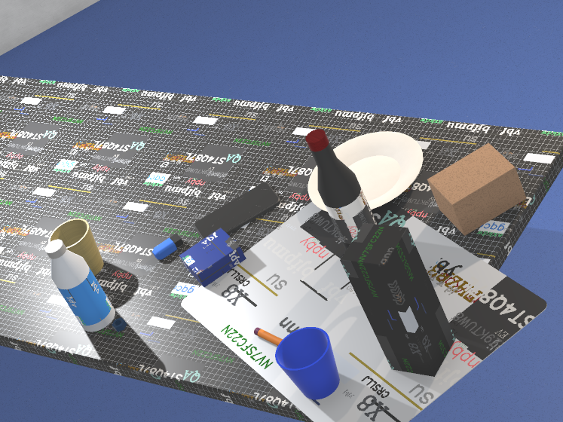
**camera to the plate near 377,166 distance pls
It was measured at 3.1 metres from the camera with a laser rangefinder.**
3.1 metres.

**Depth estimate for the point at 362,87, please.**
Approximately 4.82 metres.

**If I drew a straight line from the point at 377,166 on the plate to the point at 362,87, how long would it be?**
Approximately 1.74 metres.

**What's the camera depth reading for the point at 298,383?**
Approximately 2.68 metres.

